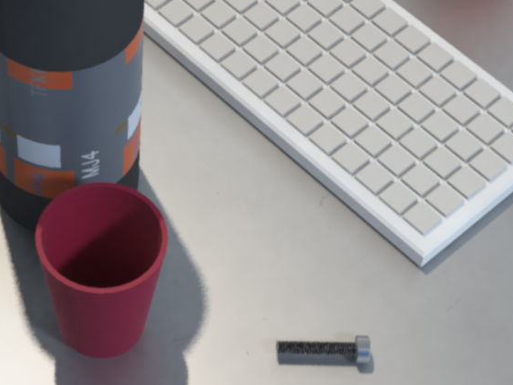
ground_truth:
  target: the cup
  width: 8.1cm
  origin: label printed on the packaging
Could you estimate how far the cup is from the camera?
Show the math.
Real size = 8.1 cm (as stated)
Endpoints: (38, 251), (155, 285)
Size in the image = sqrt((155 - 38)^2 + (285 - 251)^2) = 122 px
Focal length ≈ 1750 px
Distance = focal length * real size / size in the image = 1750 * 8.1 / 122 = 116.2 cm
